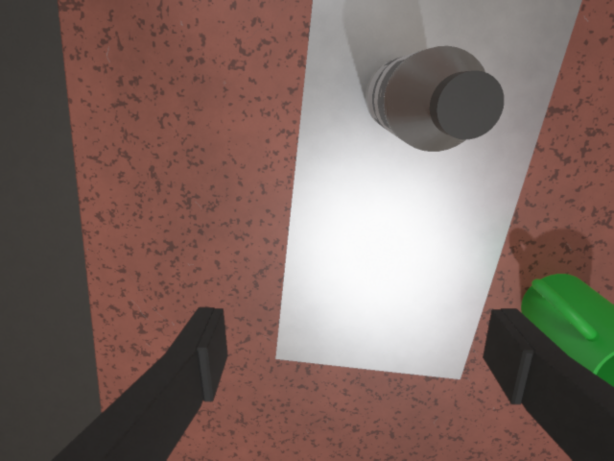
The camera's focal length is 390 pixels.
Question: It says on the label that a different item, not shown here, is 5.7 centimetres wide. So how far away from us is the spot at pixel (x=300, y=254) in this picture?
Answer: Roughly 38.4 centimetres.

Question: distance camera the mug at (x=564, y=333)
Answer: Roughly 33.1 centimetres.

